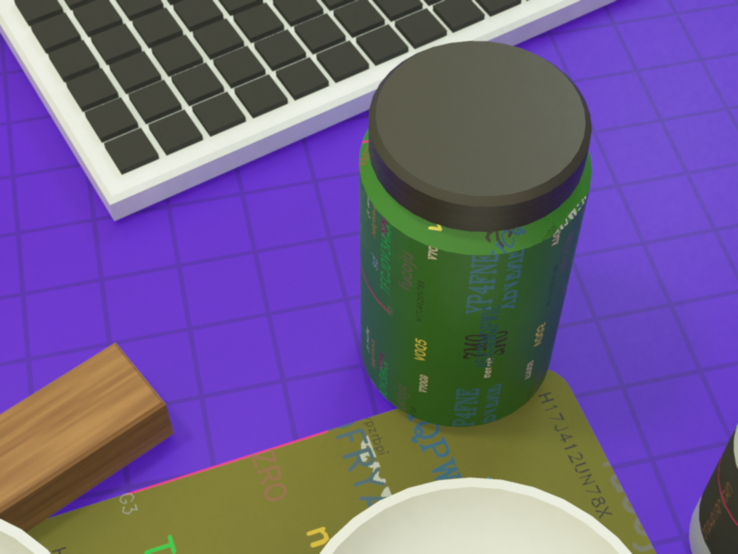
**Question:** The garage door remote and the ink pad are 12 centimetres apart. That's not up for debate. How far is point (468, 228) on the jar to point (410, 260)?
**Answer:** around 2.5 centimetres

